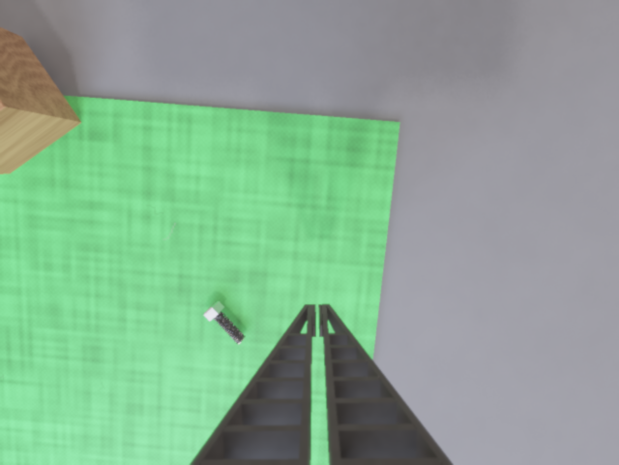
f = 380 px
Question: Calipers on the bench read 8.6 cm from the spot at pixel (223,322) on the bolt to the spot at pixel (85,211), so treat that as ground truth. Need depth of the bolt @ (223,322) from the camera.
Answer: 18.6 cm

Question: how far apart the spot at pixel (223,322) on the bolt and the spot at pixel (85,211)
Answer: 8.6 cm

